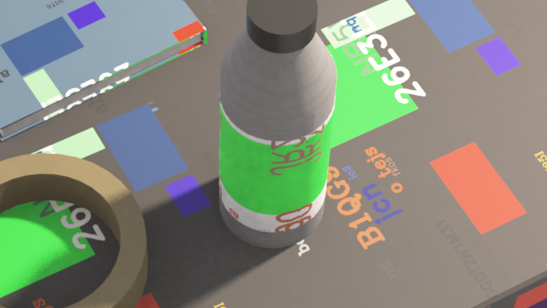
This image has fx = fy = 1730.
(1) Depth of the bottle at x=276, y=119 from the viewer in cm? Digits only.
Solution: 75.2
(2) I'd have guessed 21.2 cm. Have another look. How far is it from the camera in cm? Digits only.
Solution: 75.2
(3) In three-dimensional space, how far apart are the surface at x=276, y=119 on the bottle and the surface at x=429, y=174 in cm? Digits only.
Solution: 14.2
